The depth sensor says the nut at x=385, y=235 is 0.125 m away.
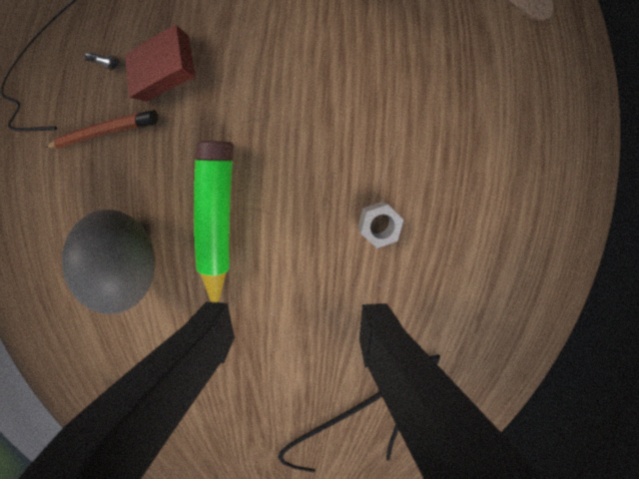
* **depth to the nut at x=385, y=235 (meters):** 0.125
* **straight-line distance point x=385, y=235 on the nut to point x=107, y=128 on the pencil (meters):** 0.17
